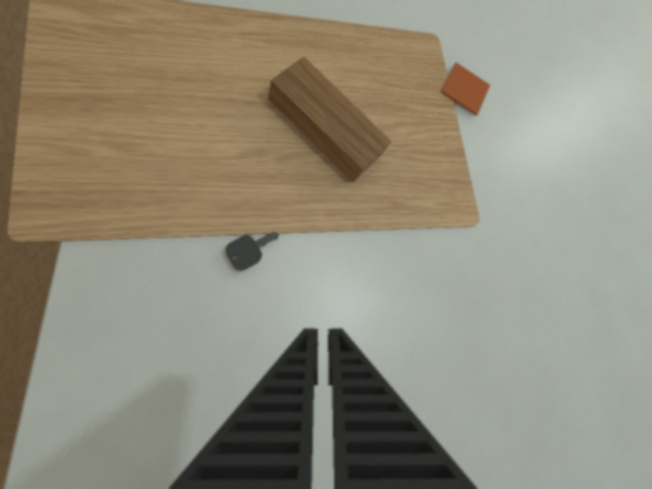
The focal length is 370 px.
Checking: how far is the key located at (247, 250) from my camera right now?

11.6 inches

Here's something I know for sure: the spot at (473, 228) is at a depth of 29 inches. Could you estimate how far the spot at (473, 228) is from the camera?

29 inches

